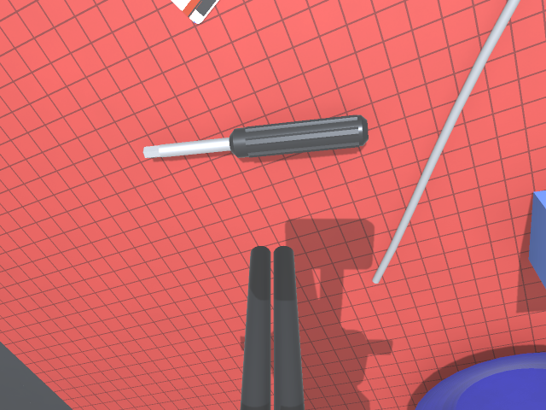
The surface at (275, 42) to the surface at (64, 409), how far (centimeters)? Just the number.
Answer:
213.1
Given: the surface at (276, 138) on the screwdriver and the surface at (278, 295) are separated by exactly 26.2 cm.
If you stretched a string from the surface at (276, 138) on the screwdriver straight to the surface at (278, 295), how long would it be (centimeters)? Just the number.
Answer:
26.2
